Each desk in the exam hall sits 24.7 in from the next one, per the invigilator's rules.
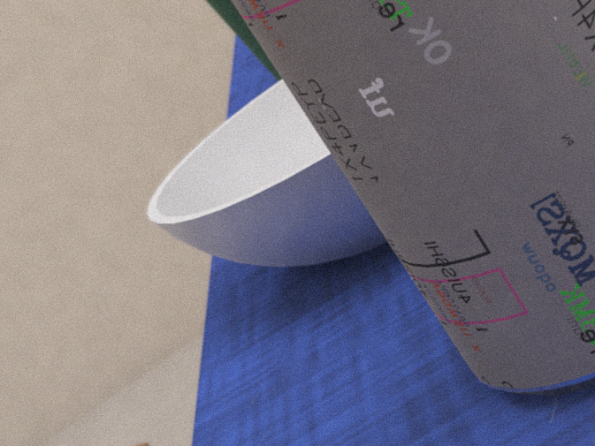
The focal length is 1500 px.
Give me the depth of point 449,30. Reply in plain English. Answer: 9.5 in, roughly.
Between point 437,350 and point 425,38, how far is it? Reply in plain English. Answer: Around 3.9 in.
